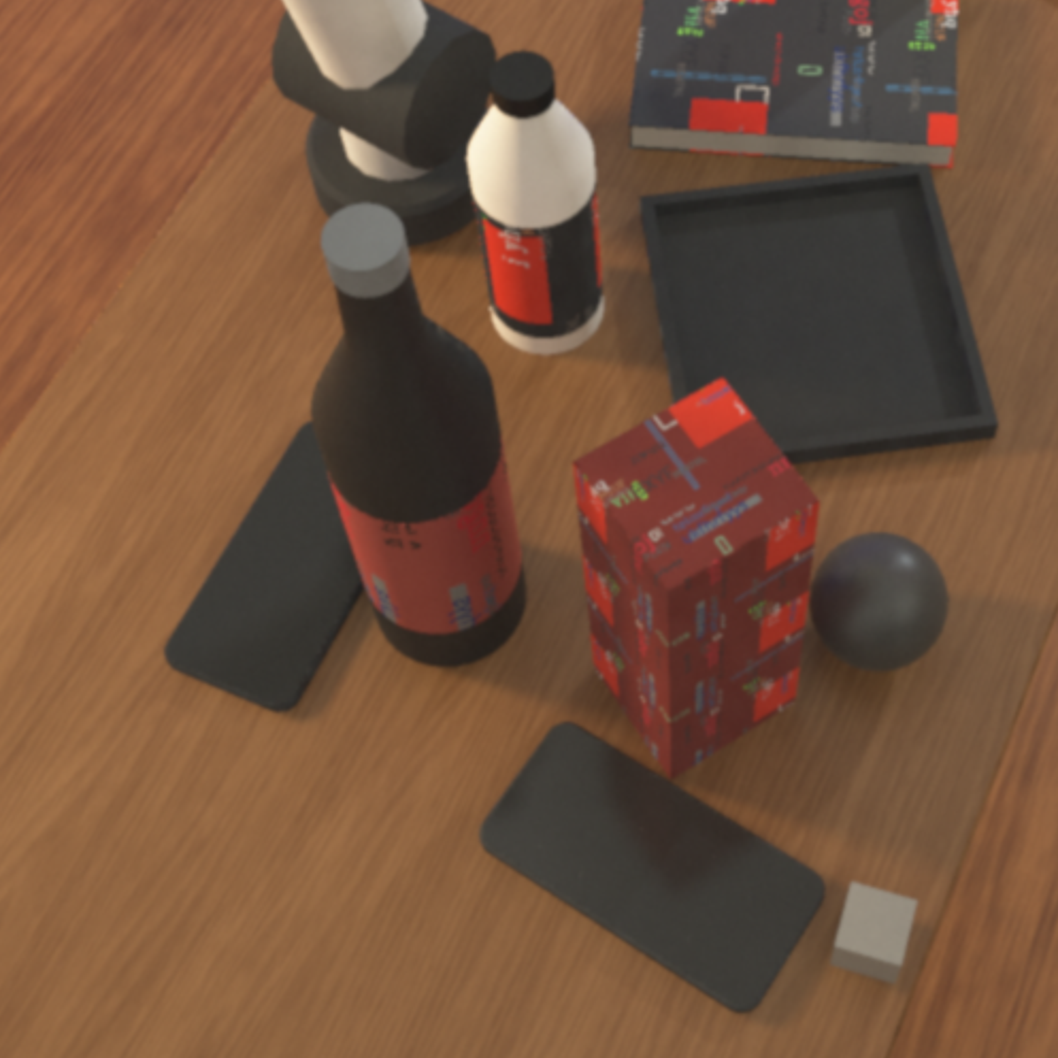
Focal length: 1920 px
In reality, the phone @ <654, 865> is 7.3 cm wide.
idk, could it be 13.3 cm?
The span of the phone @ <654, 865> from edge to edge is 7.3 cm.
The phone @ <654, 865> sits 88 cm from the camera.
